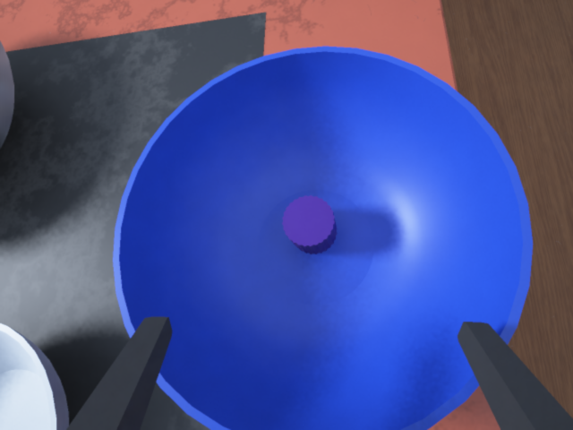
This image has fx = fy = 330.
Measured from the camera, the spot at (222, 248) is 187 mm away.
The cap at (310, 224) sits 162 mm from the camera.
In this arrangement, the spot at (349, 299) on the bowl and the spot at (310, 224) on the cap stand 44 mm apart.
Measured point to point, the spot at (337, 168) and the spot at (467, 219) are 71 mm apart.
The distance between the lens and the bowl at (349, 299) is 163 mm.
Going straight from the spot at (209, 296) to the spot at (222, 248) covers 27 mm.
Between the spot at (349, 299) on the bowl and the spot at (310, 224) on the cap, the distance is 44 mm.
